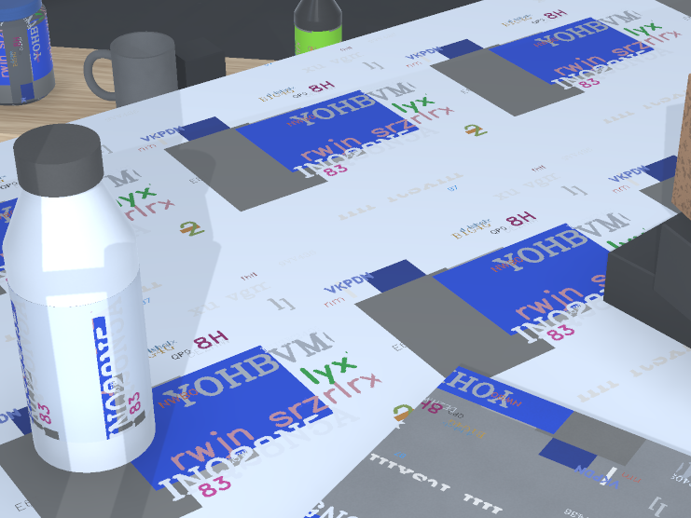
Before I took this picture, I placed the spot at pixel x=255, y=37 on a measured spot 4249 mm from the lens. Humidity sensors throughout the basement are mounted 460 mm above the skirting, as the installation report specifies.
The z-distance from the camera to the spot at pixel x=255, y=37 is 4249 mm.
